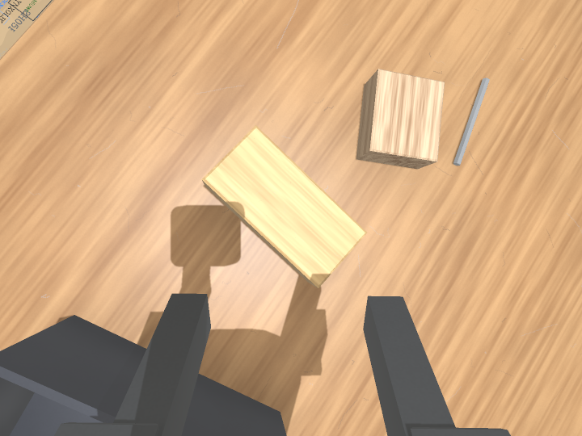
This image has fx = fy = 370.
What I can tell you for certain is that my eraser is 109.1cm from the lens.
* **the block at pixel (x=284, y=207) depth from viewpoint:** 20.5cm
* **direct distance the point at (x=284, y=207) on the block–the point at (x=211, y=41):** 12.1cm
